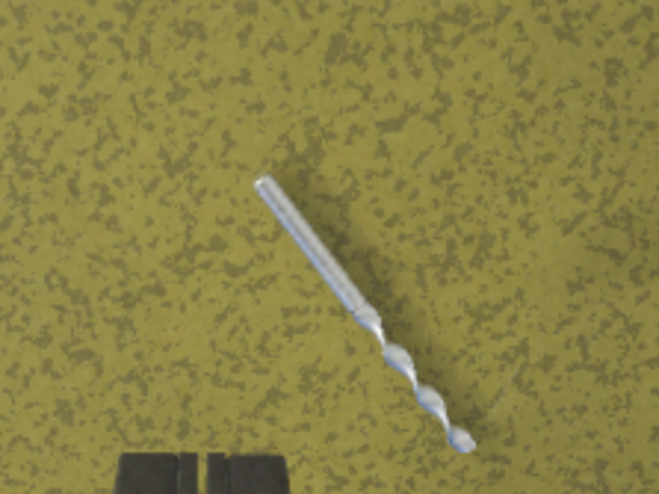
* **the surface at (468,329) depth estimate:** 7 inches
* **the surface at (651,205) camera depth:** 6.9 inches
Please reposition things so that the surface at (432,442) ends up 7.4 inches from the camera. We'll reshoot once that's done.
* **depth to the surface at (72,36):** 6.2 inches
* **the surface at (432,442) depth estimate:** 7.1 inches
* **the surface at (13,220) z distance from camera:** 6.5 inches
